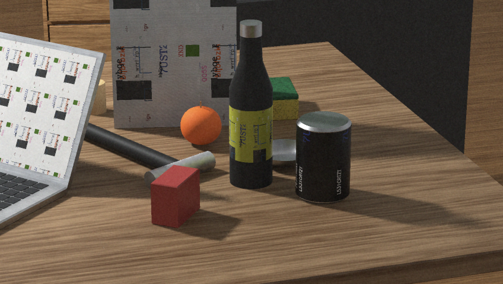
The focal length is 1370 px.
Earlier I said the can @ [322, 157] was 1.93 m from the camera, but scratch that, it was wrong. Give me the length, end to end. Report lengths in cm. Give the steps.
Depth ≈ 184.6 cm
Edge pixels: (322, 204), (324, 111)
Size in the image = √((324 − 322)² + (204 − 111)²) = 93 px
Physical size = depth × size in the image ÷ focal length = 184.6 × 93 ÷ 1370 = 12.5 cm
